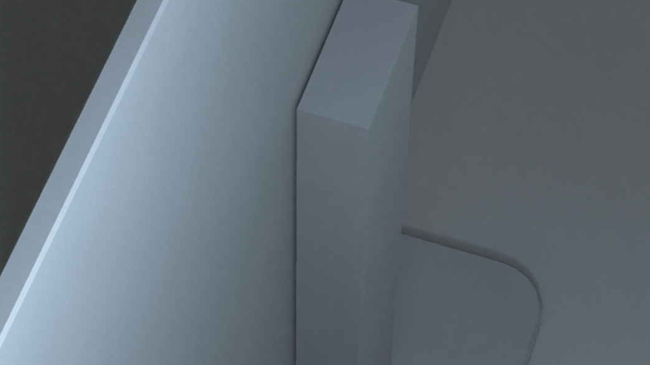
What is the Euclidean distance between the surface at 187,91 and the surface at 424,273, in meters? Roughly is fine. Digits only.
0.44
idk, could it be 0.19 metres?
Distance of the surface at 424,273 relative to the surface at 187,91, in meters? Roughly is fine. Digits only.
0.44
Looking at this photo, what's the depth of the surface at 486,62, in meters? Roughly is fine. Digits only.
1.08
